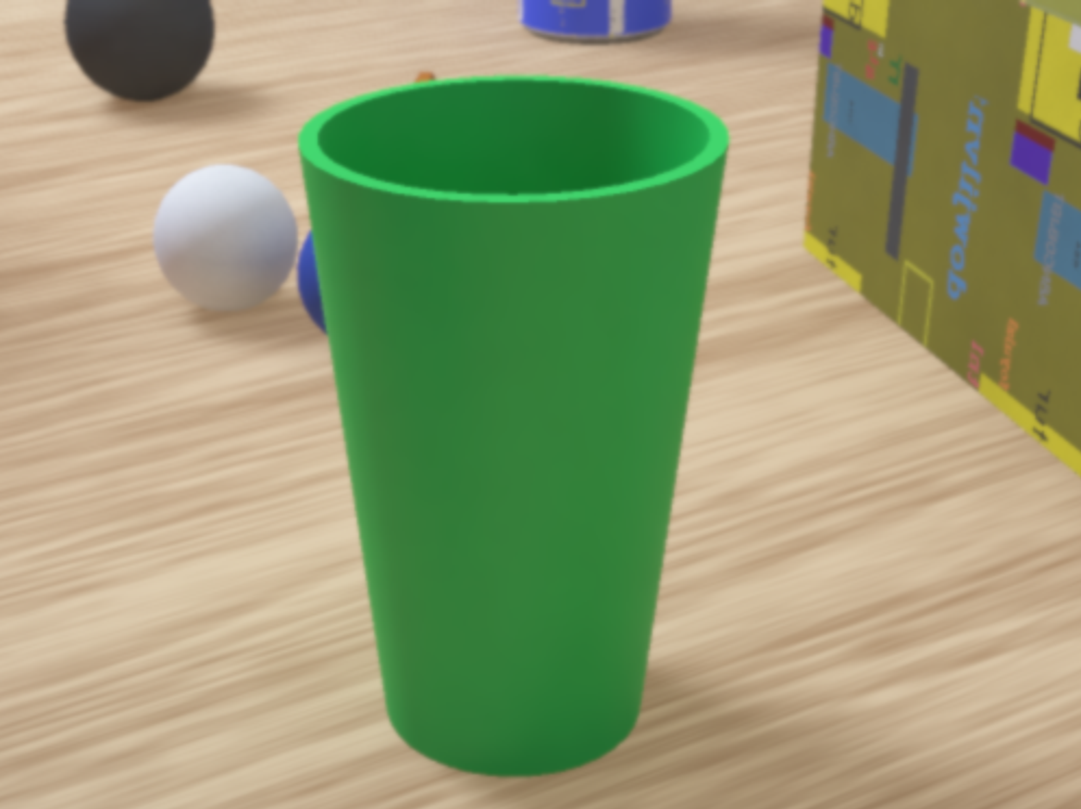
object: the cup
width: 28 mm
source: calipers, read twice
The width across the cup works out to 28 mm.
